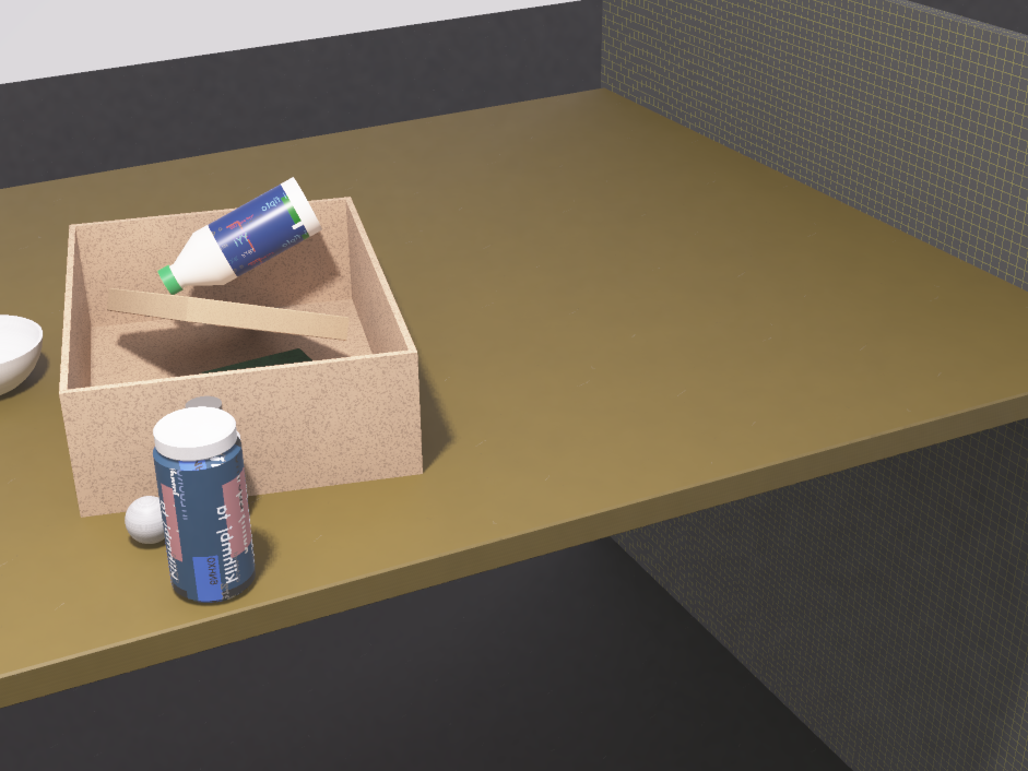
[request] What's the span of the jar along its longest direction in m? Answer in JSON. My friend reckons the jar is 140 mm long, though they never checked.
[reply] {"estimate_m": 0.152}
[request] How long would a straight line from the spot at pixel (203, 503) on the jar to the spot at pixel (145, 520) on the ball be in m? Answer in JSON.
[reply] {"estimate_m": 0.122}
